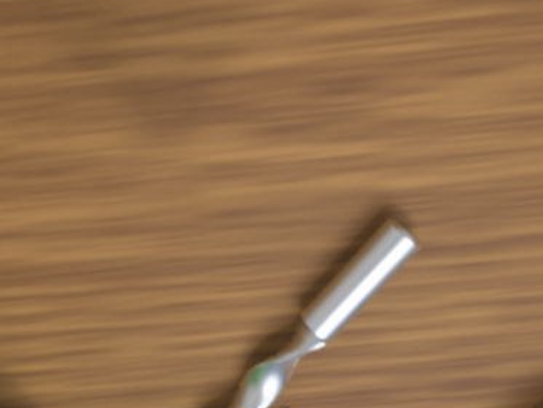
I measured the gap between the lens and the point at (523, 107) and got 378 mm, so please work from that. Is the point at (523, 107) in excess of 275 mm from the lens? yep
